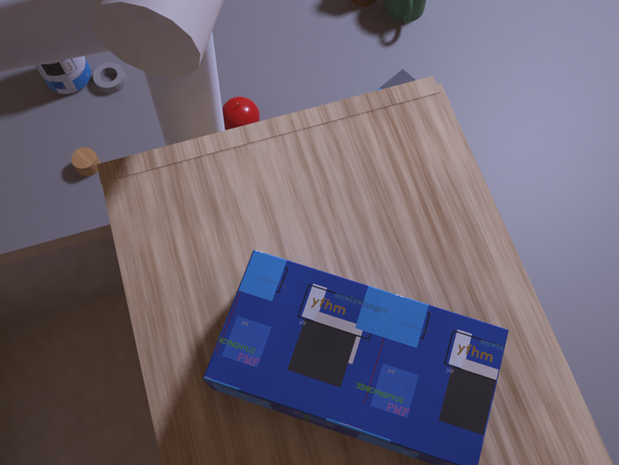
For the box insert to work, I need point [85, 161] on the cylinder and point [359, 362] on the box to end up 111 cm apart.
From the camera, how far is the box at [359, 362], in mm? 372
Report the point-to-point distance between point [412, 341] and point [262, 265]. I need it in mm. 96
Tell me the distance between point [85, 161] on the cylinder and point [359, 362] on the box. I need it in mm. 921
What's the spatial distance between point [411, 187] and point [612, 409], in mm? 772
